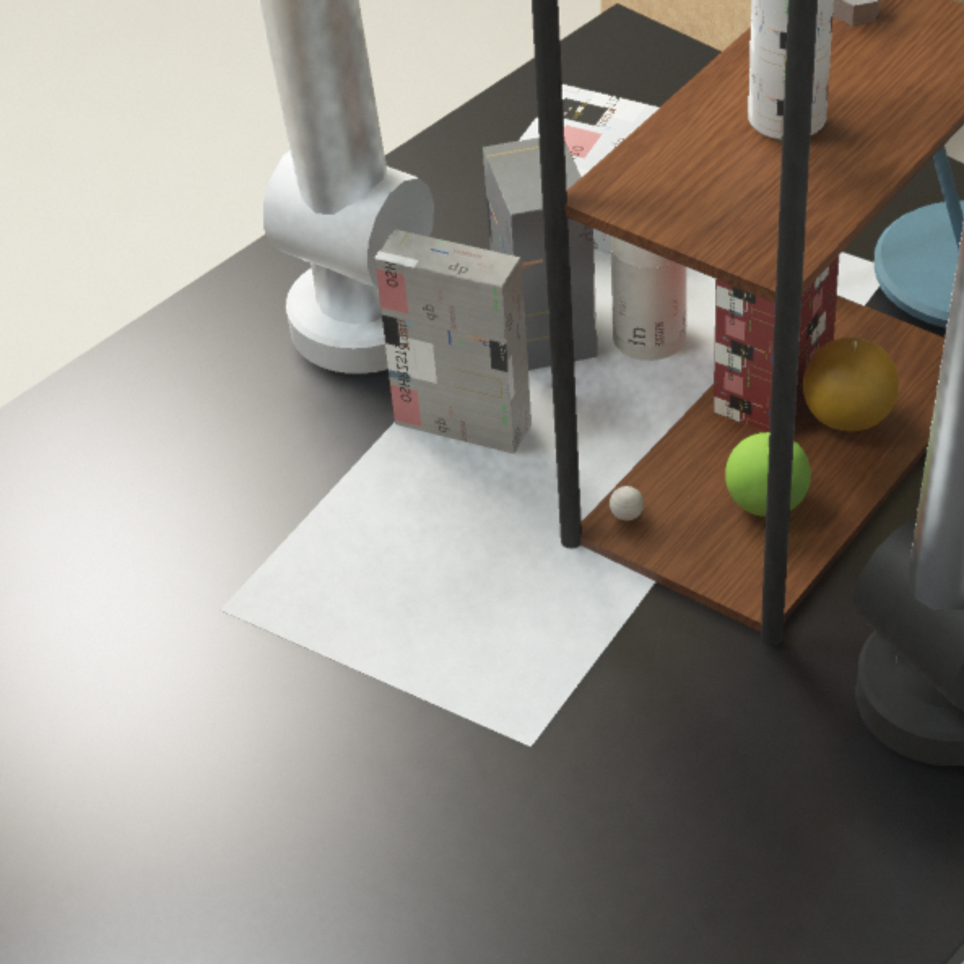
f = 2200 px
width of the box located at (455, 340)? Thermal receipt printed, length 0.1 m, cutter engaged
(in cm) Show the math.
Depth ≈ 168.8 cm
Edge pixels: (386, 345), (526, 336)
Size in pixels = √((526 - 386)² + (345 - 336)²) = 140 px
Actual size = depth × size in pixels / focal length = 168.8 × 140 / 2200 = 10.7 cm
